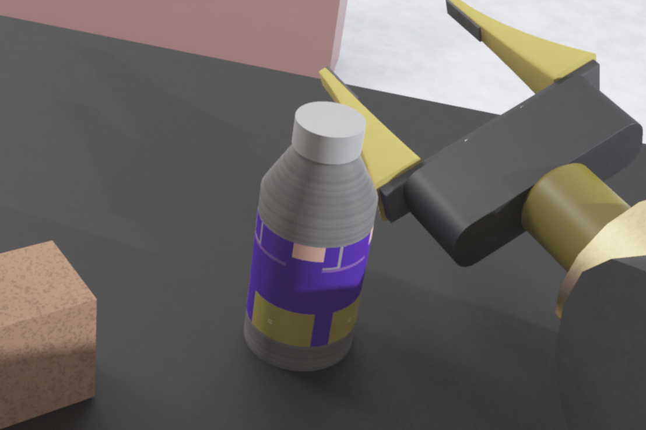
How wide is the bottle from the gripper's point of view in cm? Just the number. 5
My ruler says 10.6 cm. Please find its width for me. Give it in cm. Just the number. 10.6
